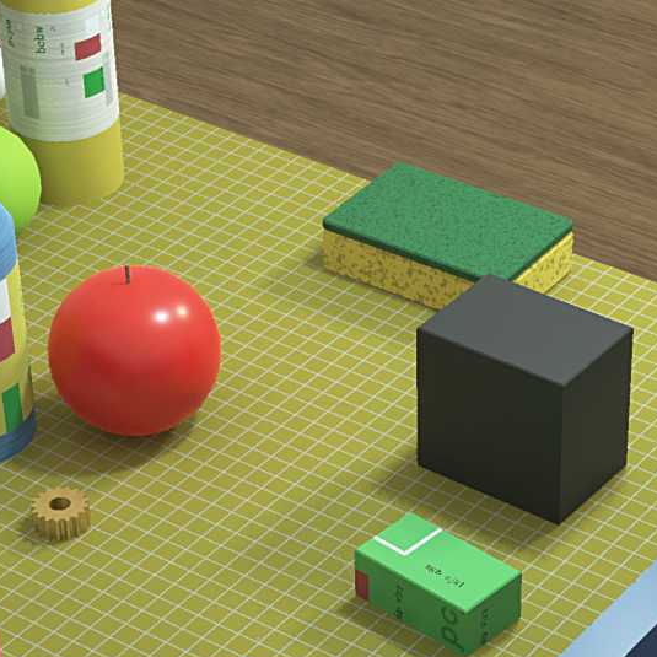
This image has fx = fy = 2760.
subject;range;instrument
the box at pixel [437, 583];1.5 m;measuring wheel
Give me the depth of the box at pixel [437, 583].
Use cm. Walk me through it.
Depth = 150.0 cm (given)
No estimate is needed, so the answer is 150.0 cm.
